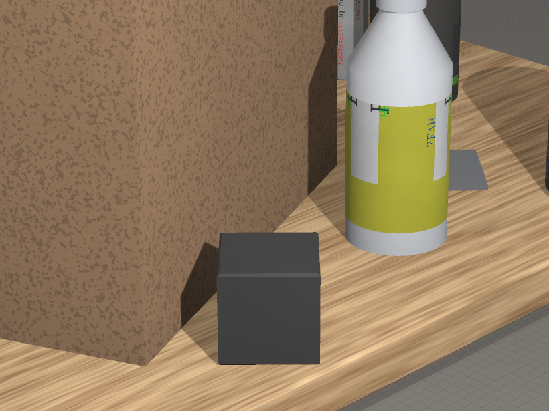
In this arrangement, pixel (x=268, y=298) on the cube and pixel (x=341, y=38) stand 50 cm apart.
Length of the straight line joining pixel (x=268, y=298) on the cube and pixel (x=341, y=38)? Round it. 50 cm.
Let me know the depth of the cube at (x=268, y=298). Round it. 103 cm.
